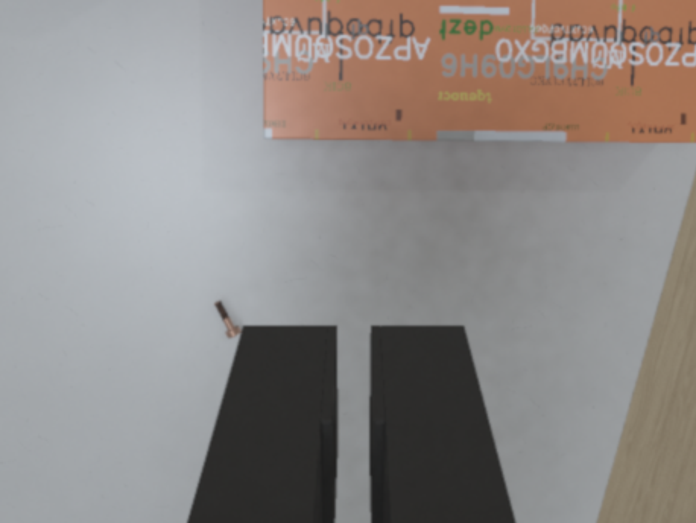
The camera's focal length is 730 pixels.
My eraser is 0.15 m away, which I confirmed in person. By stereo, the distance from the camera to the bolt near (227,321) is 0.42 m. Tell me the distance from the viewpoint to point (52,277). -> 0.414 m
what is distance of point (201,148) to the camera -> 0.408 m
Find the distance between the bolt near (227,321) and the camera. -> 0.42 m
